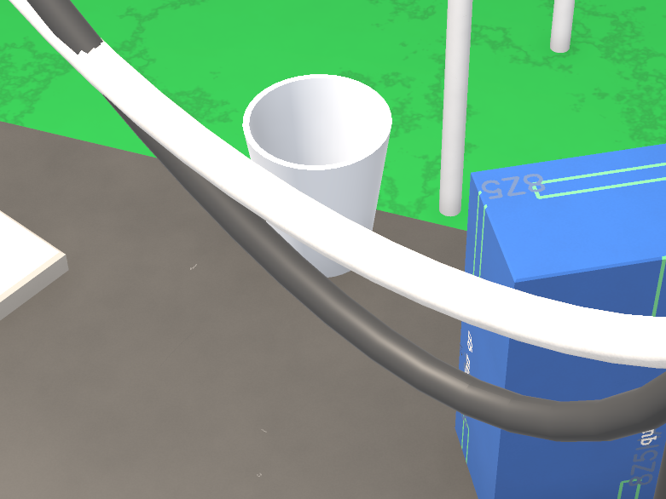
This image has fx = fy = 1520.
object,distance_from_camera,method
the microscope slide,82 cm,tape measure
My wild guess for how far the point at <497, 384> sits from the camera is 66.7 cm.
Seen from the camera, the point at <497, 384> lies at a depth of 58.7 cm.
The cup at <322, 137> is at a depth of 75.8 cm.
